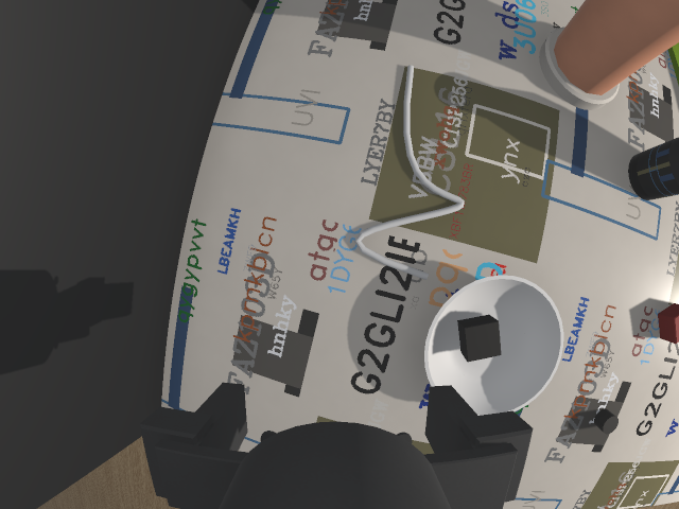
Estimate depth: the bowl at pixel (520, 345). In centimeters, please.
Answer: 26.9
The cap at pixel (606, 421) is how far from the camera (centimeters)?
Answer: 23.9
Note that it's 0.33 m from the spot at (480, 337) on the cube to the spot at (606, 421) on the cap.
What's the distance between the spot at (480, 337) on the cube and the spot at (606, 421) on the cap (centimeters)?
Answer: 33
